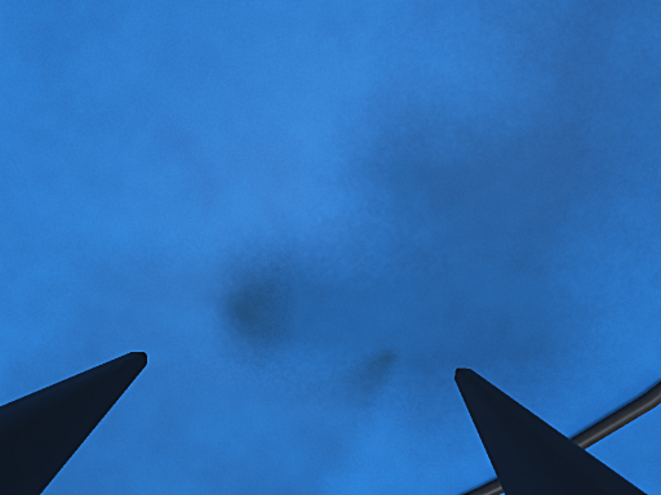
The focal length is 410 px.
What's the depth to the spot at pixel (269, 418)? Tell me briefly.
The camera is 183 mm from the spot at pixel (269, 418).
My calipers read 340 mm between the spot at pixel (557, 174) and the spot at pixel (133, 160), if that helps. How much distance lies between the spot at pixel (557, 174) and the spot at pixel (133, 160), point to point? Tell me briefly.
340 mm, going by the figure you gave.
